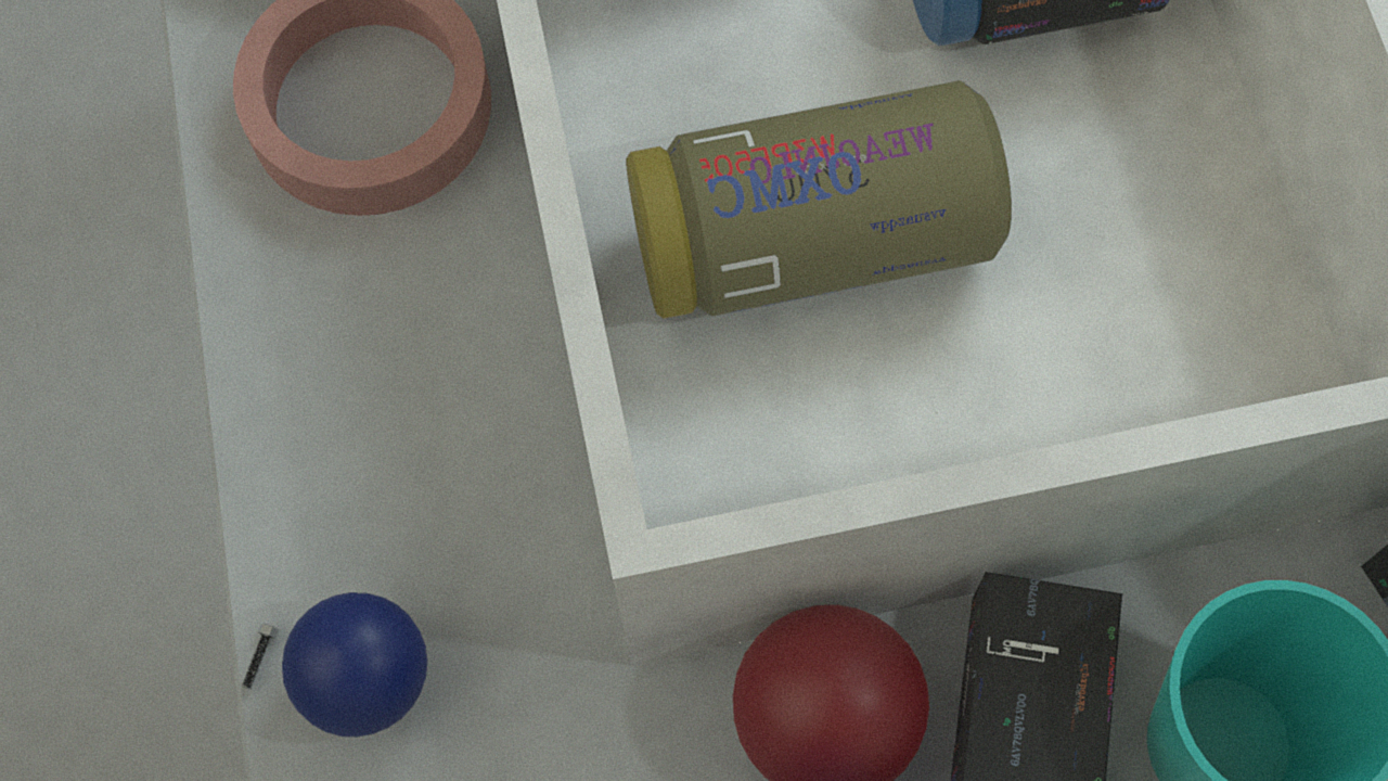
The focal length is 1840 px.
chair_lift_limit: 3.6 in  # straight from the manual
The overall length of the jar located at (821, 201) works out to 5.3 in.
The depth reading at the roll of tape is 28 in.
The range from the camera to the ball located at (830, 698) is 23.4 in.
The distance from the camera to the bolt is 26.2 in.
